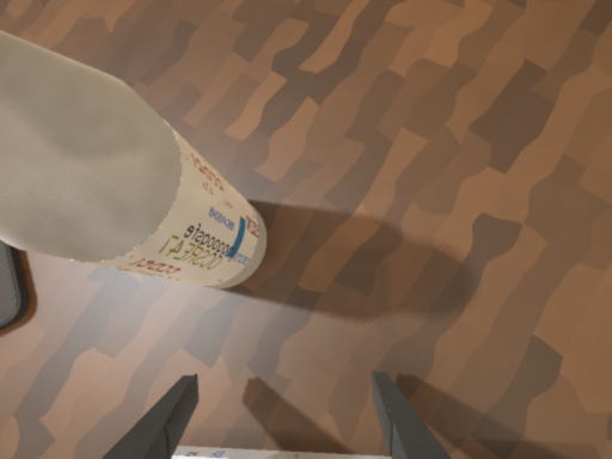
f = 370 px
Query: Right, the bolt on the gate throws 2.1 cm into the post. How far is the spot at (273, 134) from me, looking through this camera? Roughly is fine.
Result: Approximately 19 cm
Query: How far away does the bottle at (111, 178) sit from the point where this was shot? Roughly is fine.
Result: Approximately 8 cm
